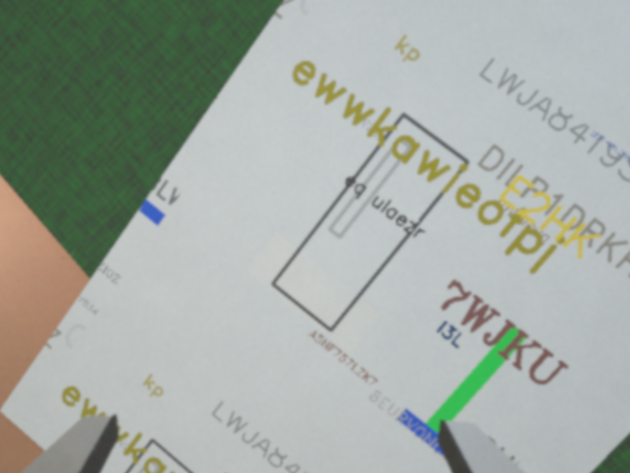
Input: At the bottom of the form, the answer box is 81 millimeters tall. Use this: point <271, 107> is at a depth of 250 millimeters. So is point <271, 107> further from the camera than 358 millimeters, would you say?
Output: No.
